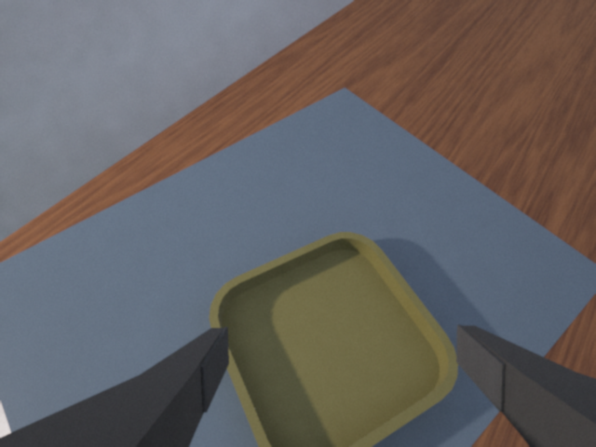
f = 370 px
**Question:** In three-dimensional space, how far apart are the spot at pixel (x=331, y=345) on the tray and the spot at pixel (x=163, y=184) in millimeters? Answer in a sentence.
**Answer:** The vector from the spot at pixel (x=331, y=345) on the tray to the spot at pixel (x=163, y=184) has a length of 251 mm.

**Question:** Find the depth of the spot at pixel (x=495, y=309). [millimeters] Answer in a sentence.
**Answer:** In camera coordinates, the spot at pixel (x=495, y=309) has a depth of 332 mm.

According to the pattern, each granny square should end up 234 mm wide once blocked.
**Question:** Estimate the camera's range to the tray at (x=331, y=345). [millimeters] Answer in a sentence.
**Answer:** In camera coordinates, the tray at (x=331, y=345) has a depth of 307 mm.

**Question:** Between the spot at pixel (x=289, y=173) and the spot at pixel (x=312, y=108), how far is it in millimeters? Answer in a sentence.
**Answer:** The direct distance between the spot at pixel (x=312, y=108) and the spot at pixel (x=289, y=173) works out to 121 mm.

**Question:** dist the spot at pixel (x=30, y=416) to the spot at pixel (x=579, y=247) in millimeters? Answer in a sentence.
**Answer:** As the crow flies, the spot at pixel (x=30, y=416) to the spot at pixel (x=579, y=247) is 511 mm.

